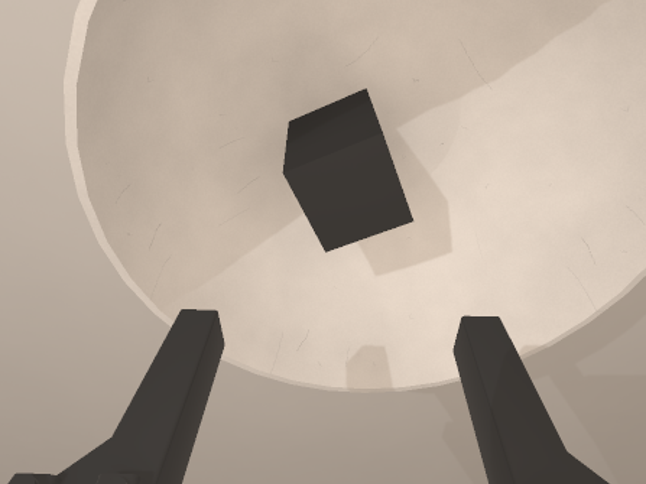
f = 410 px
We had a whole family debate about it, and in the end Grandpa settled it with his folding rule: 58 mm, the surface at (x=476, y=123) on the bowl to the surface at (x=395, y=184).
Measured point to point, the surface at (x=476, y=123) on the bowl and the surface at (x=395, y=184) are 58 mm apart.
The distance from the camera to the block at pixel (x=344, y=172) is 128 mm.
